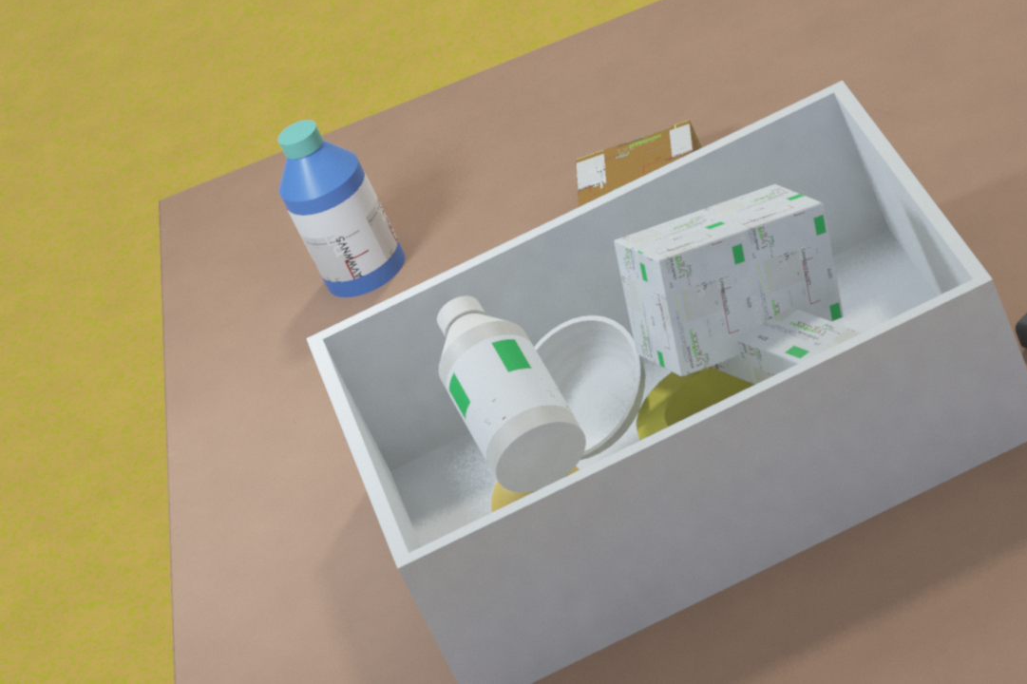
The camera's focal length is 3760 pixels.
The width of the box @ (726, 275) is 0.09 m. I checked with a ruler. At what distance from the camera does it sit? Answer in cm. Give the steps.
Actual span ~ 9.0 cm (from the question)
Edges: (705, 209), (748, 331)
Span in pixels = sqrt((748 - 705)**2 + (331 - 209)**2) = 129 px
Depth = focal length * actual span / span in pixels = 3760 * 9.0 / 129 = 262.3 cm
